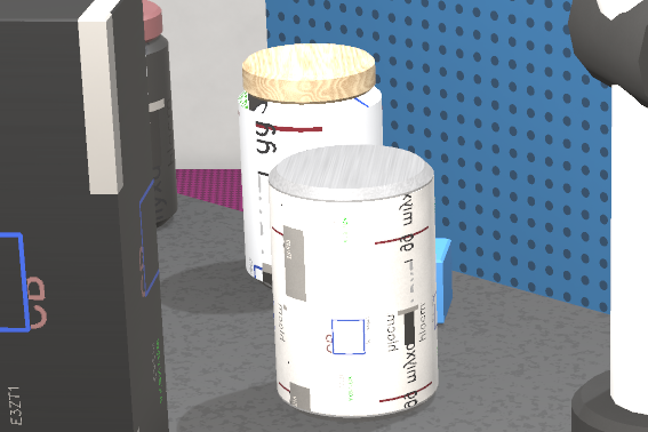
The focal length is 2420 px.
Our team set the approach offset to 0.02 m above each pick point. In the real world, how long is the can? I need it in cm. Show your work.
Distance ≈ 109.0 cm
Edge pixels: (349, 144), (357, 420)
Span in the image = √((357 − 349)² + (420 − 144)²) = 276 px
Physical span = distance × span in the image / focal length = 109.0 × 276 / 2420 = 12.4 cm
